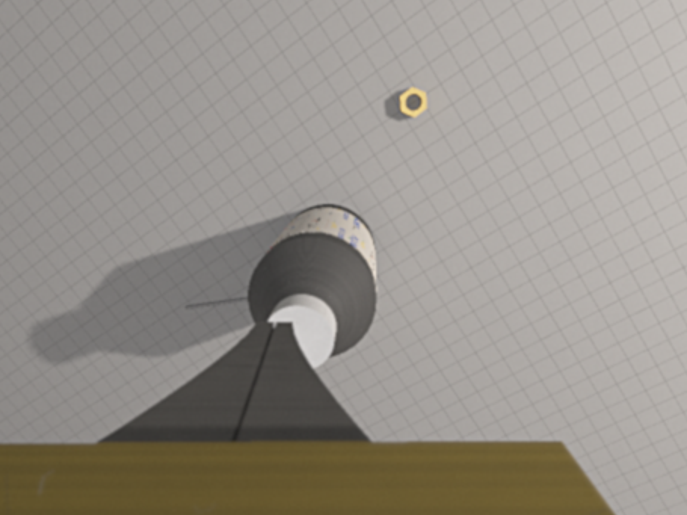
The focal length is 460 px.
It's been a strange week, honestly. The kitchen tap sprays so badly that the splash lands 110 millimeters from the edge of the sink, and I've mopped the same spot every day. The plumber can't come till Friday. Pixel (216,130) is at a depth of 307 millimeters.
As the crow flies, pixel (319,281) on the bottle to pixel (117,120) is 206 millimeters.
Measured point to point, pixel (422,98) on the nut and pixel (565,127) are 94 millimeters apart.
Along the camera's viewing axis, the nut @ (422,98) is 286 millimeters out.
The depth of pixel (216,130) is 307 millimeters.
